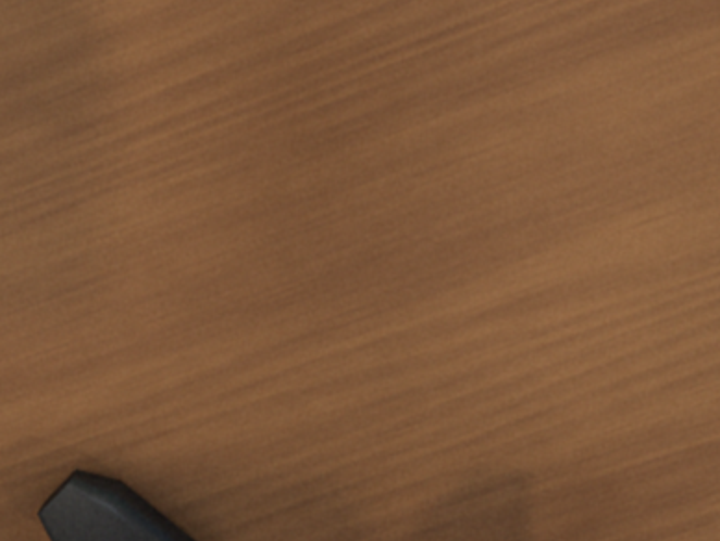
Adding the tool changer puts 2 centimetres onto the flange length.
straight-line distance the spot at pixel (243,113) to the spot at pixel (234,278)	2 centimetres
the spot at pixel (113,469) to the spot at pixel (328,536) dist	3 centimetres
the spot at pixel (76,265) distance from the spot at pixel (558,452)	7 centimetres
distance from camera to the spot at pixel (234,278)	16 centimetres
